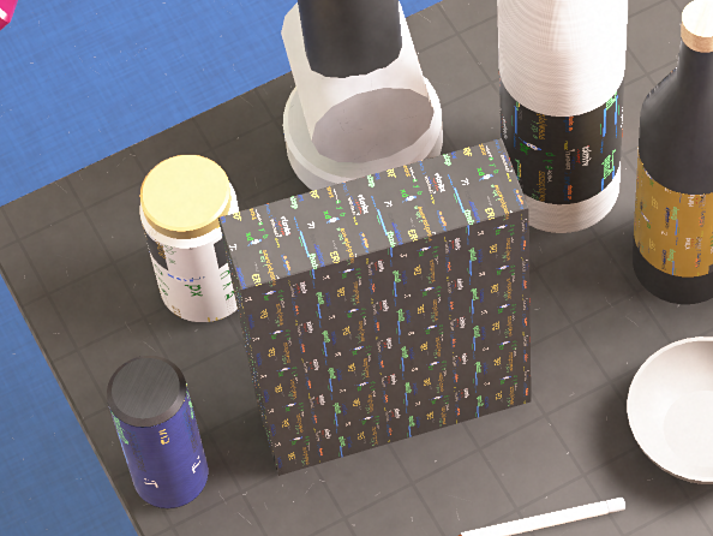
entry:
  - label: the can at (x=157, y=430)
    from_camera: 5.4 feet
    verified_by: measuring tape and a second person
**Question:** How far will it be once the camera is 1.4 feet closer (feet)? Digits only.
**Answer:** 4

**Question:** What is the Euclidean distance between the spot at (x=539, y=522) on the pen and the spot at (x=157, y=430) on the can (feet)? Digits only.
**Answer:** 0.9

